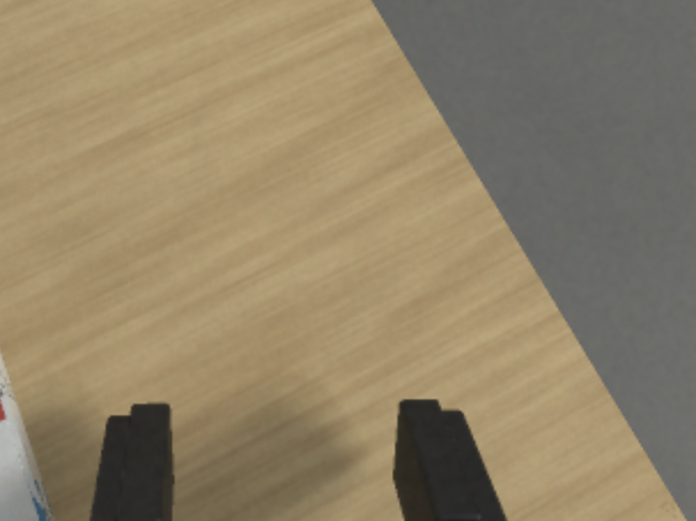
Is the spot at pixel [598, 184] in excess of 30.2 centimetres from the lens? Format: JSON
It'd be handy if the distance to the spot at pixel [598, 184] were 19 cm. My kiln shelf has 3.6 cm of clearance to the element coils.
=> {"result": false}
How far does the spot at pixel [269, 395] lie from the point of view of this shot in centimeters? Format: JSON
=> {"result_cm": 17.1}
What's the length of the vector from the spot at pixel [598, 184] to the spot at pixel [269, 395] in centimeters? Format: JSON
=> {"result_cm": 8.2}
